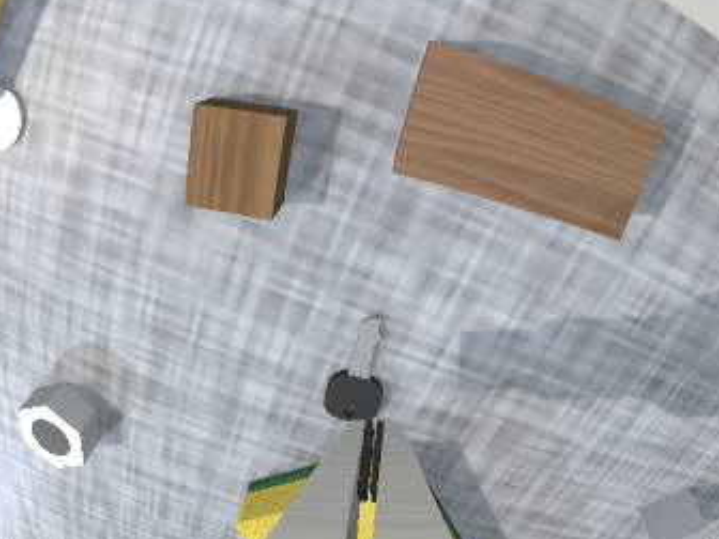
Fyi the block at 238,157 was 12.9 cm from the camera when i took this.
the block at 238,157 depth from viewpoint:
12.9 cm
